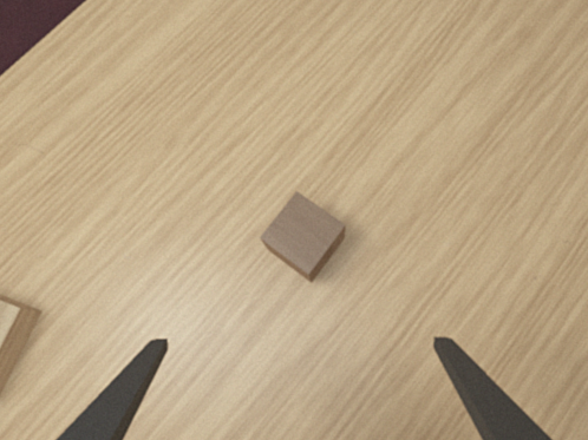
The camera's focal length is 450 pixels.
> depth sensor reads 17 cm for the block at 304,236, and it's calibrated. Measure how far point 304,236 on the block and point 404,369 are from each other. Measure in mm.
From point 304,236 on the block to point 404,369 it is 65 millimetres.
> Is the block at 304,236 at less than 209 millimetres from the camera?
Yep
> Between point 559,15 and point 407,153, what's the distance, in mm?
Between point 559,15 and point 407,153, the distance is 105 millimetres.
